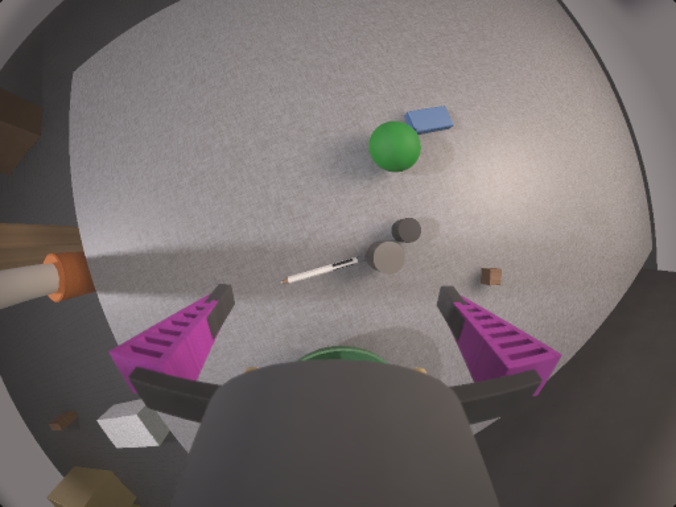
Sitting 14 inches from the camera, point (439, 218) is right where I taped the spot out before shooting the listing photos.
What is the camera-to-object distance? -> 14 inches
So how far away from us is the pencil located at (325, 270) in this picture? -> 13.1 inches
